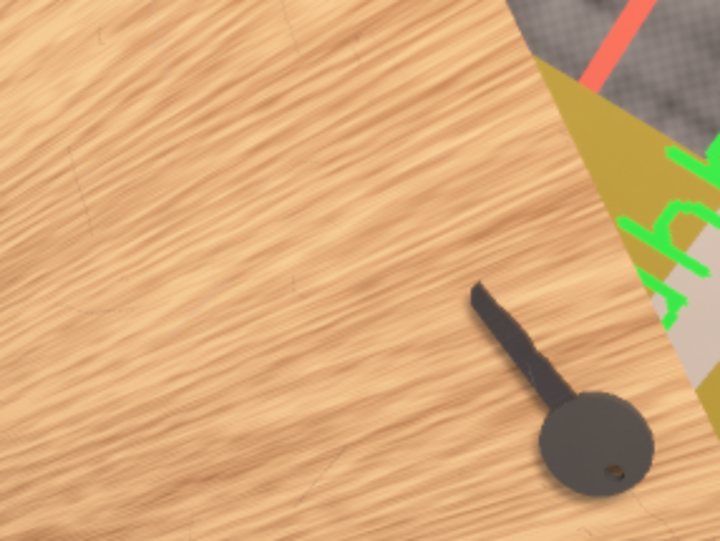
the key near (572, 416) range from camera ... 20.6 cm
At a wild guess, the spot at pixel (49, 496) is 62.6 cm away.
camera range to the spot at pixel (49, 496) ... 26.4 cm
